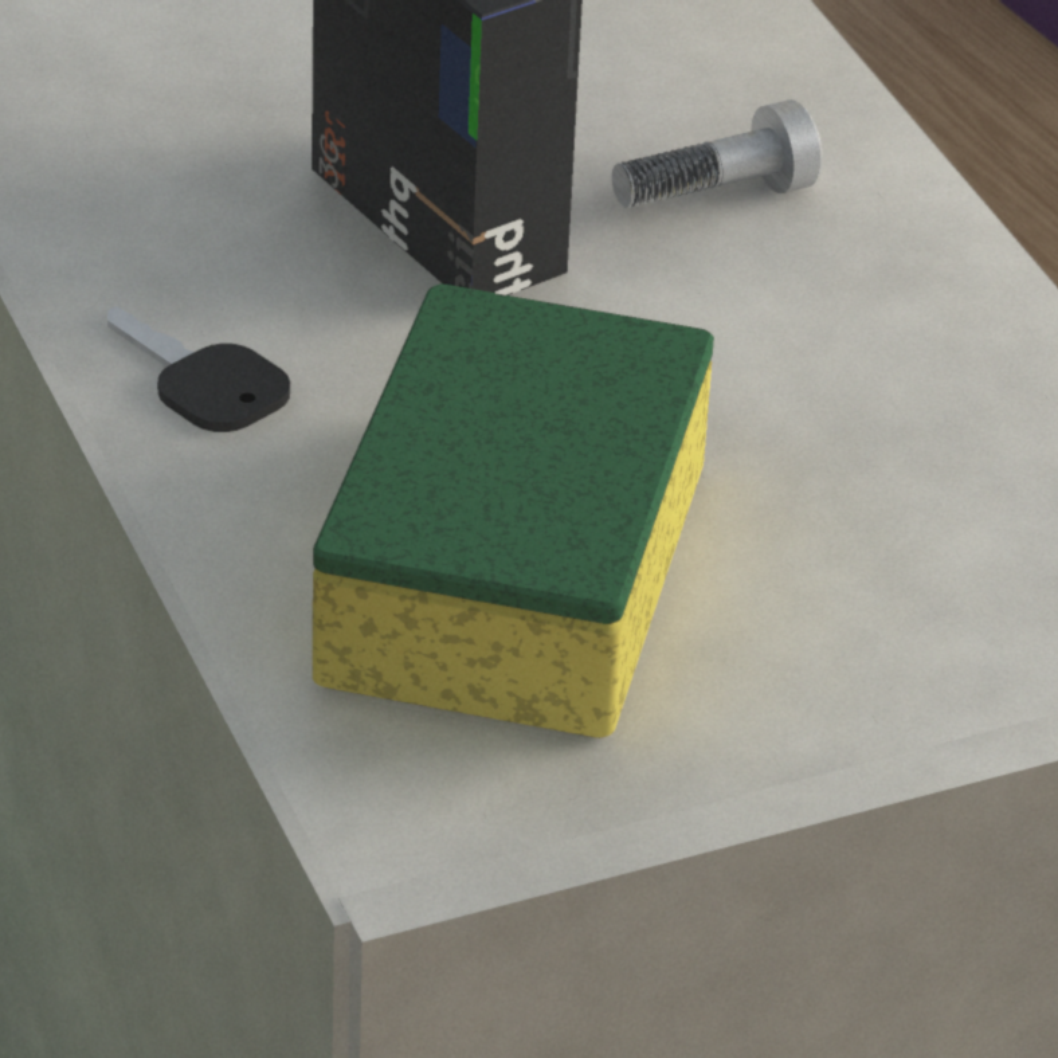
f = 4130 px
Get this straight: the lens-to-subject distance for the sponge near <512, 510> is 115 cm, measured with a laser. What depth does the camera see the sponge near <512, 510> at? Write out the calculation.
Depth ≈ 115.0 cm (from the question)
Answer: 115.0 cm
